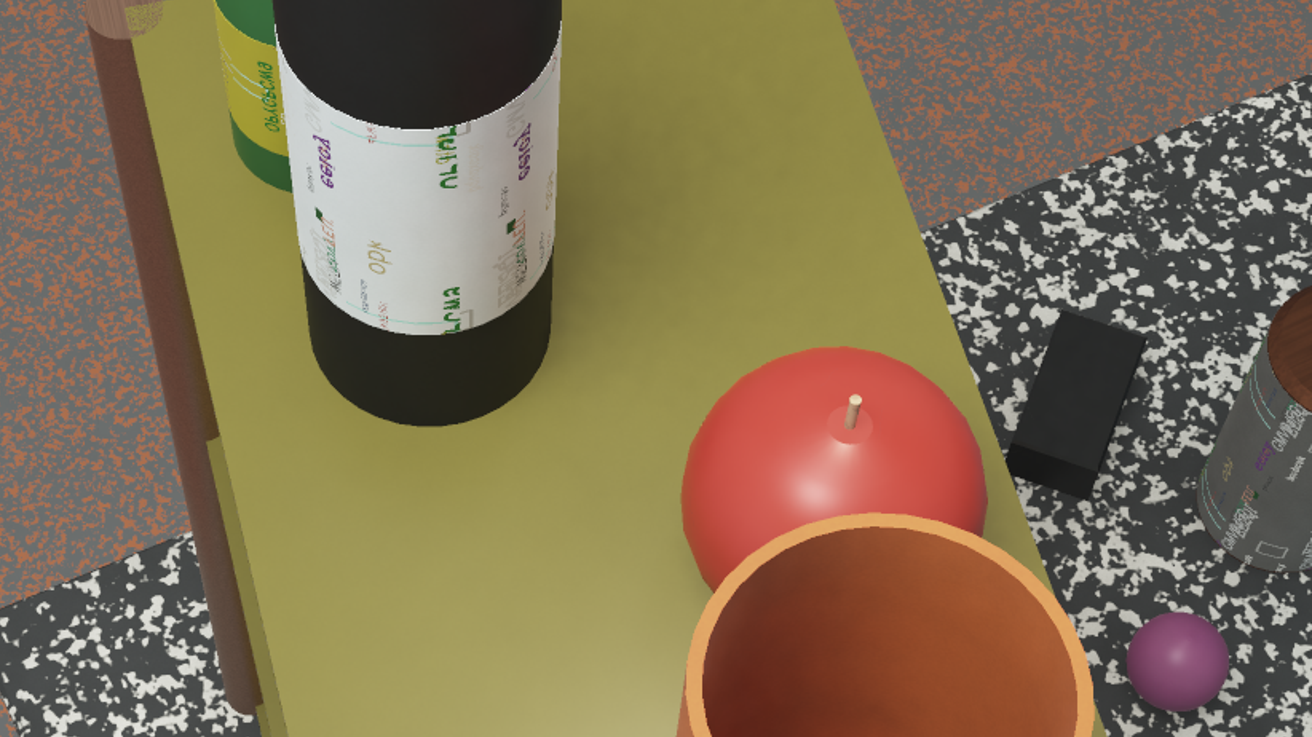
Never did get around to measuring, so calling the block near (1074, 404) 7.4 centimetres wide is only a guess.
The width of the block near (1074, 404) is 3.7 centimetres.
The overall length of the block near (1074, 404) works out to 7.5 centimetres.
